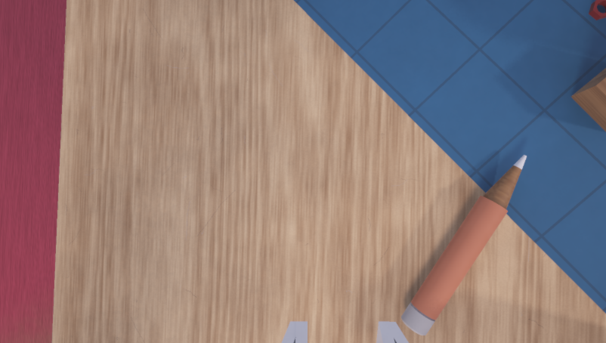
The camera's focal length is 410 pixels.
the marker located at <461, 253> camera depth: 8.7 in
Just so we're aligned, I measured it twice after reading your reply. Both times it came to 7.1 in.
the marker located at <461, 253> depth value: 7.1 in
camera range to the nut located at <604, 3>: 7.2 in
